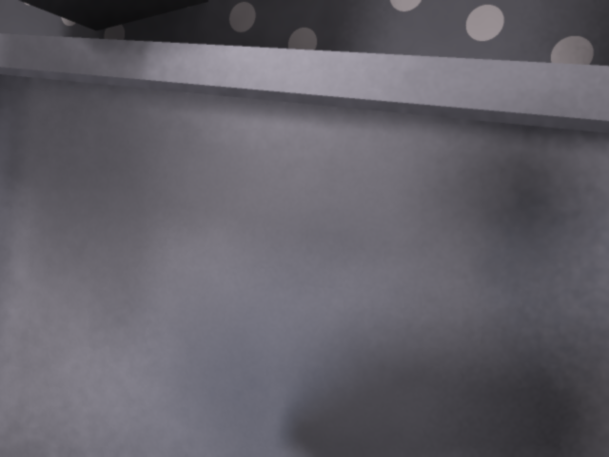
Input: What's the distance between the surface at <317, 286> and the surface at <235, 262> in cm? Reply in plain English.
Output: Close to 2 centimetres.
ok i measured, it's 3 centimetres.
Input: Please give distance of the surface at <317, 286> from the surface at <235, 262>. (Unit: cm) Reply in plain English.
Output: It's 3 centimetres.
